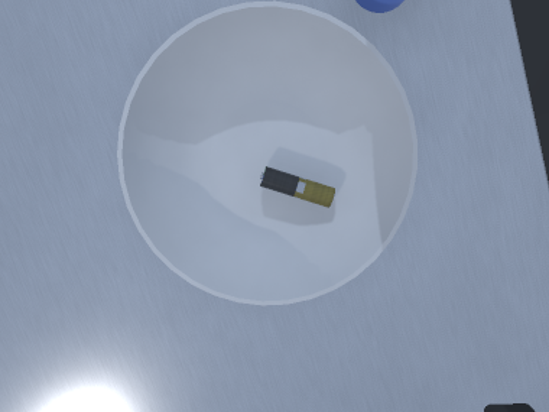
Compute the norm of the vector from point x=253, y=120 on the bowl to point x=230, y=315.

142 millimetres

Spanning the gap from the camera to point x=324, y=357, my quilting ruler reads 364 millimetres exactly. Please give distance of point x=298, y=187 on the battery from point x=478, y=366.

186 millimetres

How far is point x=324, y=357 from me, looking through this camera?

364 millimetres

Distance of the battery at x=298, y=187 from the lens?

330 millimetres

